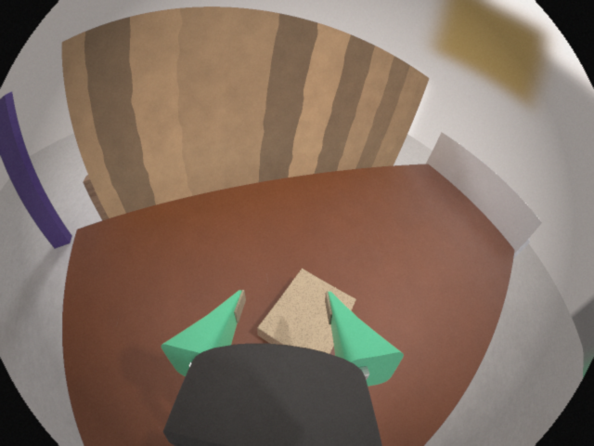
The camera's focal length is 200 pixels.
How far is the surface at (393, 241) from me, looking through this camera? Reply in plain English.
That's 40 cm.
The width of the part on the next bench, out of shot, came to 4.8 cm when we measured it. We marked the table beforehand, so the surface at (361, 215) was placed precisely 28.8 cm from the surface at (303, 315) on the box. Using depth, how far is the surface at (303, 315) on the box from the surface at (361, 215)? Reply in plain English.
28.8 cm
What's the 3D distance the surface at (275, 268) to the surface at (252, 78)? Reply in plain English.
It comes to 47.3 cm.
